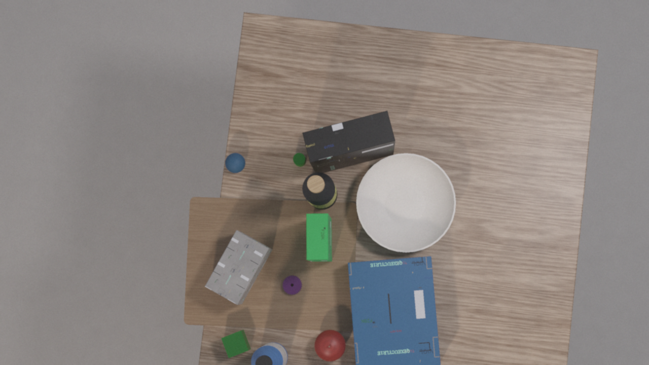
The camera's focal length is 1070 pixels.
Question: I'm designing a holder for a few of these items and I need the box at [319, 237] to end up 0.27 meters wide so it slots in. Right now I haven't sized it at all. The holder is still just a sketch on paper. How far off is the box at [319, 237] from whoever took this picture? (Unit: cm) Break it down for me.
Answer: True size ≈ 4.5 cm
Edge pixels: (306, 237), (331, 237)
Apparent size = 331 − 306 = 25 px
Depth = focal length × true size ÷ apparent size = 1070 × 4.5 ÷ 25 = 192.6 cm
